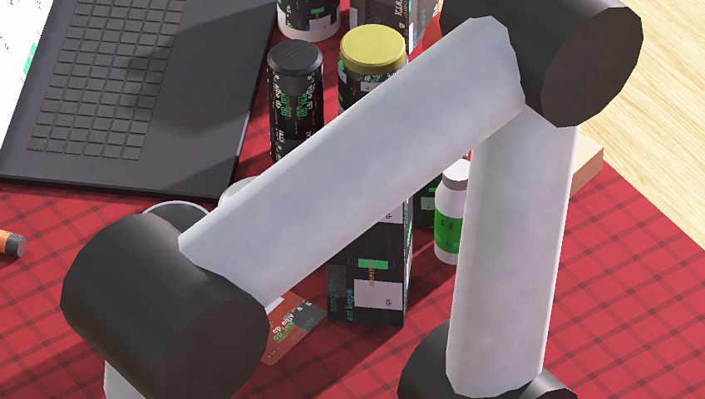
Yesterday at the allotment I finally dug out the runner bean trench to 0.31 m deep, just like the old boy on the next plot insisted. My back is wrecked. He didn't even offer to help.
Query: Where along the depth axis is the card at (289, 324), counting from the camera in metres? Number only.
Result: 2.62
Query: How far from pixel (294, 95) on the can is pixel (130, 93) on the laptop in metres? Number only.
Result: 0.22
